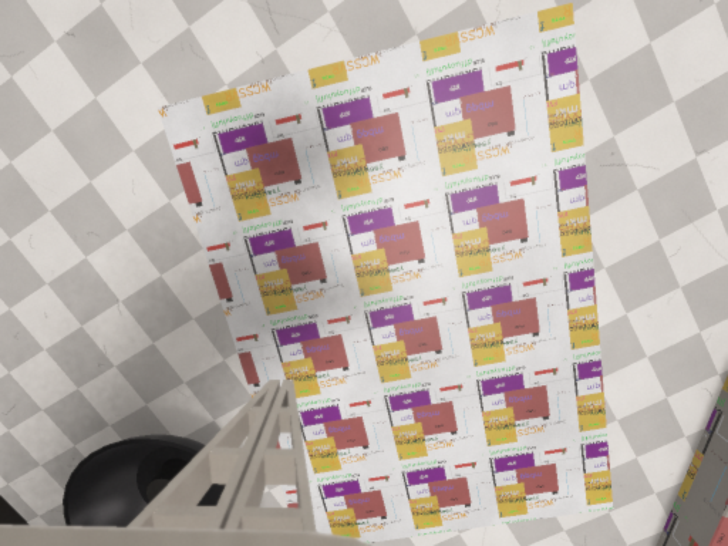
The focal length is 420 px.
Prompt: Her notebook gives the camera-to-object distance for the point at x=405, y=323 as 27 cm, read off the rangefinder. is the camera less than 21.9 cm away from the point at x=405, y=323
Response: Nope.

